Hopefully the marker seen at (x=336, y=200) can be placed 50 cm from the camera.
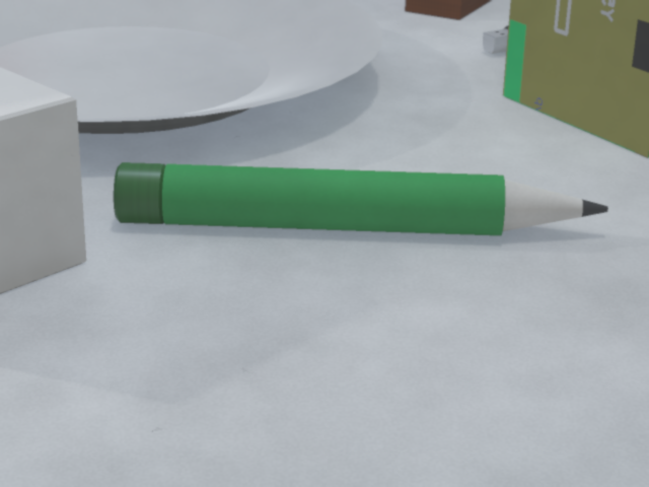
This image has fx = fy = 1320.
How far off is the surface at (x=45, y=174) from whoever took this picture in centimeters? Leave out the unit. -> 34.4
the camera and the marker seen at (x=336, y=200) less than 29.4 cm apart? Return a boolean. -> false
